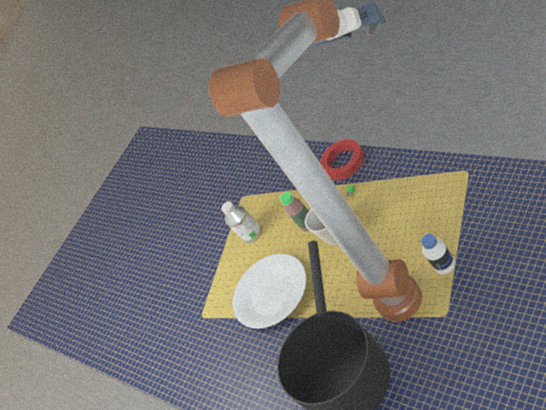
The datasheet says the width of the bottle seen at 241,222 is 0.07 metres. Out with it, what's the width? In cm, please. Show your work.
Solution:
Real size = 7.0 cm (as stated)
So the width is 7.0 cm.
